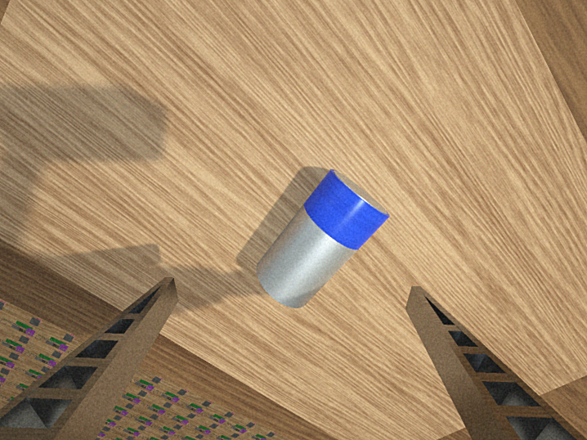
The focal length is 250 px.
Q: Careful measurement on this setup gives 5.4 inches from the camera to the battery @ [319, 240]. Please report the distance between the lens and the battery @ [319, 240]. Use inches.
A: 5.4 inches.
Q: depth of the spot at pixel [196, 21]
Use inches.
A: Approximately 5.2 inches.
